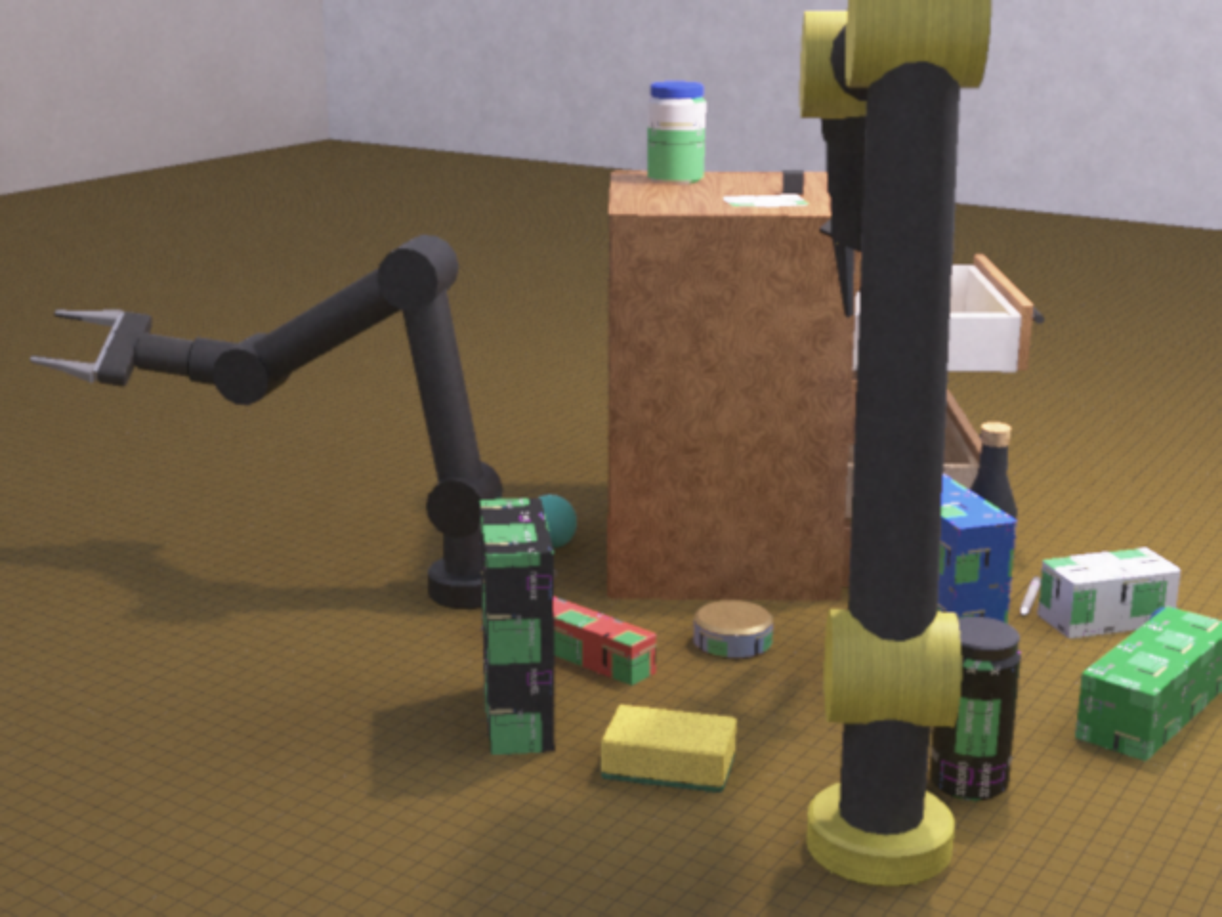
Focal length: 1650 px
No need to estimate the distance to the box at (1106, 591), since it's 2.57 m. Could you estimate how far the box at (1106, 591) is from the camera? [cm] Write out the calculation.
Depth ~ 257.0 cm (given)
Answer: 257.0 cm
